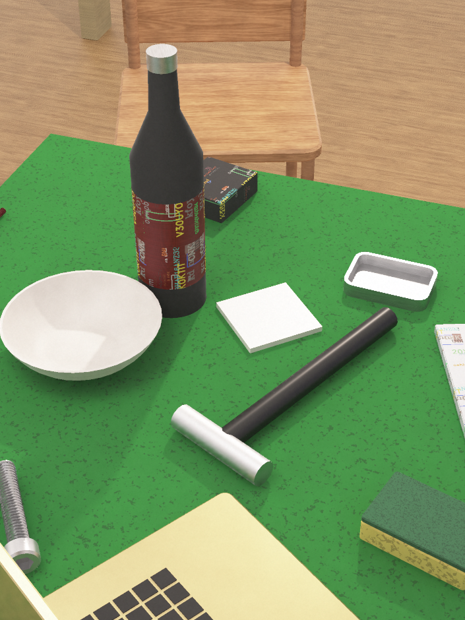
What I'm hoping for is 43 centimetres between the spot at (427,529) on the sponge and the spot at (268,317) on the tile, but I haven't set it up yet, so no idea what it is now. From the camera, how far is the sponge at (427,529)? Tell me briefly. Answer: 93.2 centimetres or so.
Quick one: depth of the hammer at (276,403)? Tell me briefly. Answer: Roughly 106.4 centimetres.
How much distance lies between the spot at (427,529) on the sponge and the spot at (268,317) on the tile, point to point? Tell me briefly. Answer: About 34.3 centimetres.
